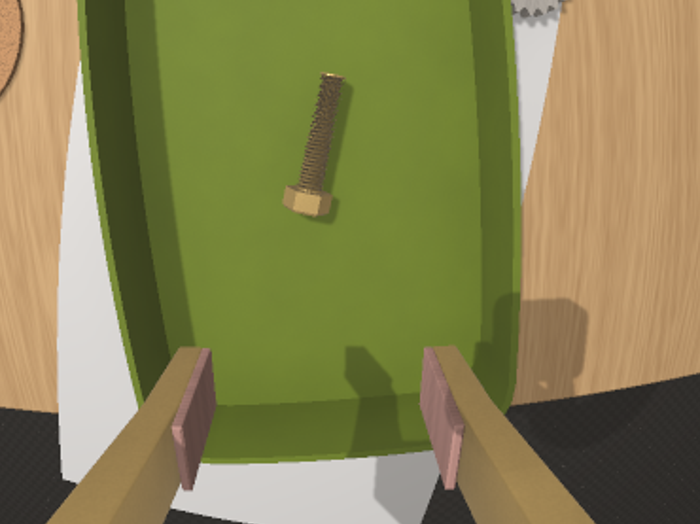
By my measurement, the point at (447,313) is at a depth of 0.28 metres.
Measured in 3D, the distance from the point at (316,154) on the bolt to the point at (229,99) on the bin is 0.049 metres.
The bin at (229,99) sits 0.243 metres from the camera.
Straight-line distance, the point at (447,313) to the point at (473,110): 0.102 metres.
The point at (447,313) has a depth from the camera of 0.28 metres.
